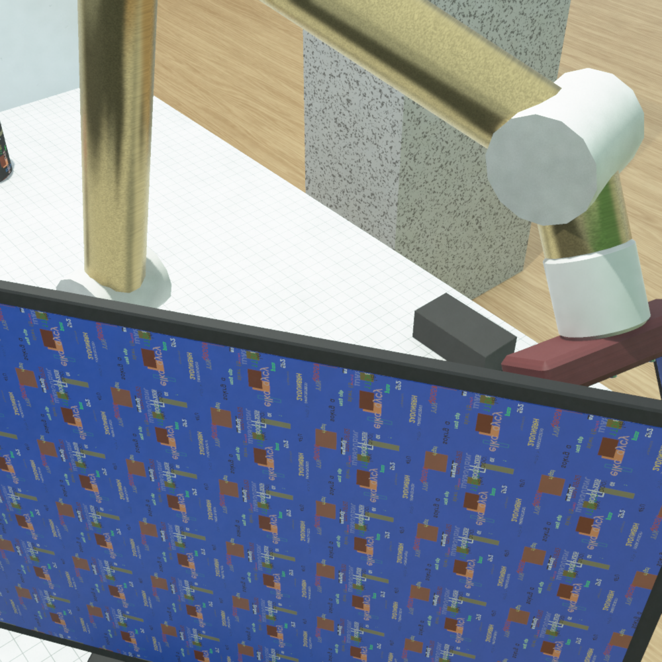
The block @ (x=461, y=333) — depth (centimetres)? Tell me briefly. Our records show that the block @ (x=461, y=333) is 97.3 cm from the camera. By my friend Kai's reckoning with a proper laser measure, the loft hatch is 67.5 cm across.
The camera is 97.3 cm from the block @ (x=461, y=333).
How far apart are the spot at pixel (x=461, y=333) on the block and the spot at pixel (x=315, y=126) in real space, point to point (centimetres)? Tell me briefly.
Straight line: 125.5 cm.
